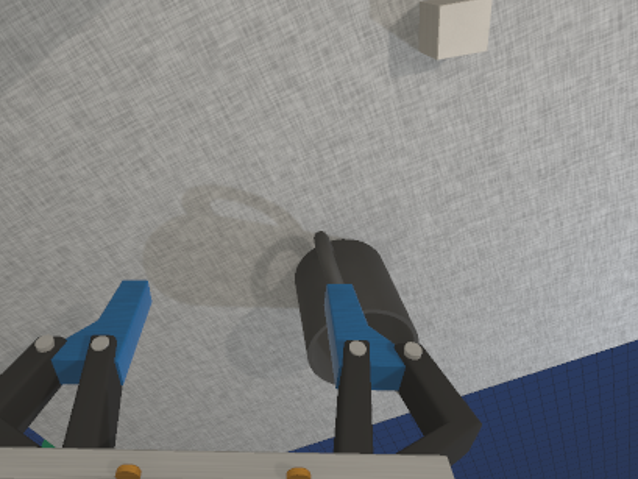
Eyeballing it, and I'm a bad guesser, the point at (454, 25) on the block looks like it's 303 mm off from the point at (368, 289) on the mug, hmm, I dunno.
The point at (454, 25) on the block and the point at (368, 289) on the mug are 171 mm apart.
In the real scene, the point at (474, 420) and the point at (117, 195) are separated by 265 mm, point to point.
